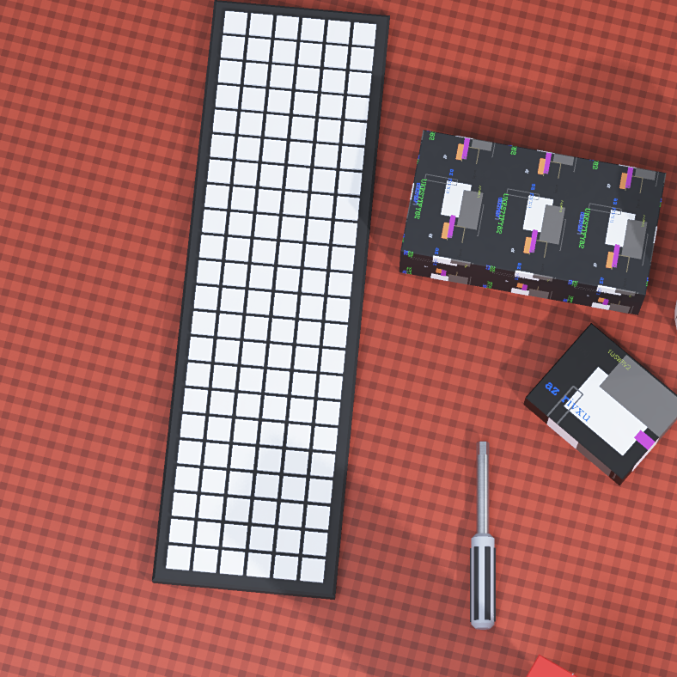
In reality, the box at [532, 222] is 0.1 meters wide.
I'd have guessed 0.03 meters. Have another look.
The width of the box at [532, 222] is 0.1 meters.
